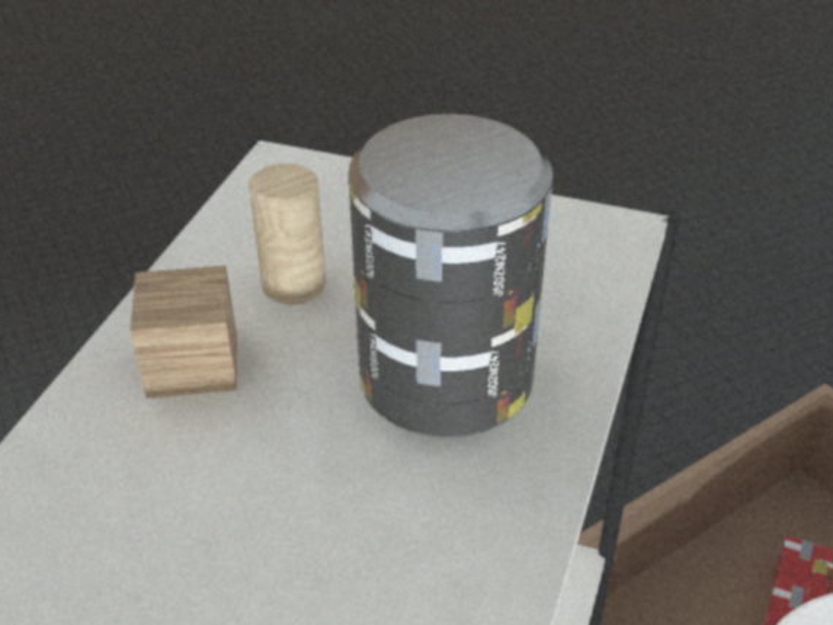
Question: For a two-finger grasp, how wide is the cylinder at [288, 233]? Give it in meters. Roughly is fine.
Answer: Close to 0.03 m.

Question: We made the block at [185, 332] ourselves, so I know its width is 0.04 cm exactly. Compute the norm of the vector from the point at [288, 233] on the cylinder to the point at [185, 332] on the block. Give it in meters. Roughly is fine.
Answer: 0.07 m or so.

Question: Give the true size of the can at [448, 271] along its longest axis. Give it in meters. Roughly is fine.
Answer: around 0.13 m

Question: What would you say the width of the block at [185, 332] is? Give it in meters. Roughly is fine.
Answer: That 0.04 cm doesn't fit this picture. I'd estimate 0.04 m.

